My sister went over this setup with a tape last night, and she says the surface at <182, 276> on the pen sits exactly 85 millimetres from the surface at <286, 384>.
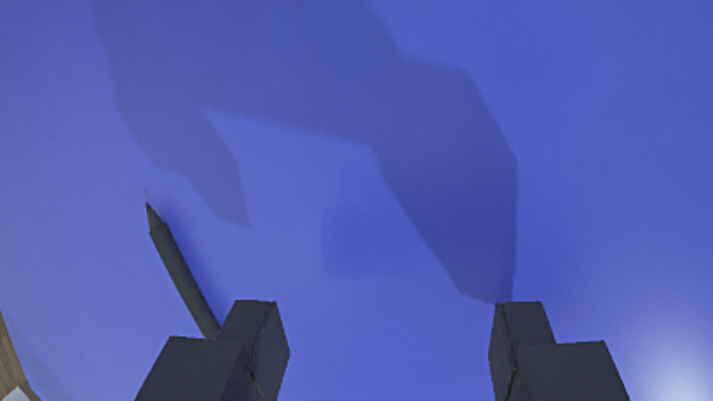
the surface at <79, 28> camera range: 197 millimetres
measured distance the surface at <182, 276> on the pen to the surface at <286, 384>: 85 millimetres
